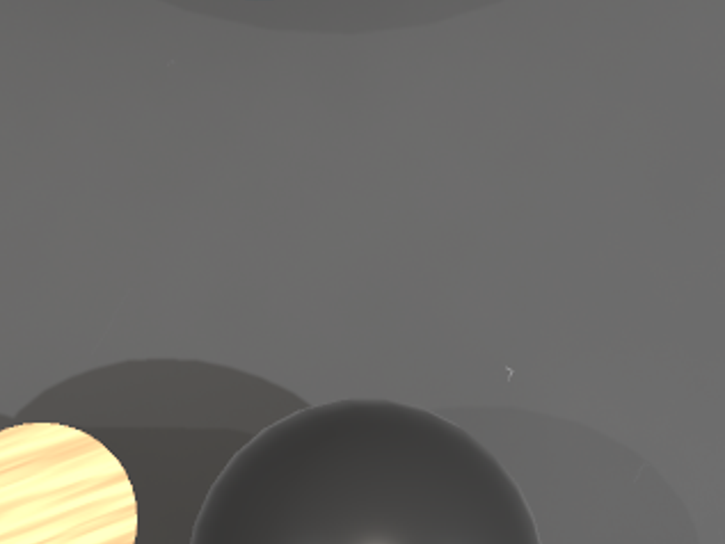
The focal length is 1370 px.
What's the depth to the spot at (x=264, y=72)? 0.3m.
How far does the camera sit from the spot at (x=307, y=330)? 0.3m.
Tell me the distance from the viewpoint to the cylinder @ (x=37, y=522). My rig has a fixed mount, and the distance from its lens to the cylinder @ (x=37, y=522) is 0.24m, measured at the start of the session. 0.24m.
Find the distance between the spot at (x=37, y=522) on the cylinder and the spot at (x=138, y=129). 0.09m.
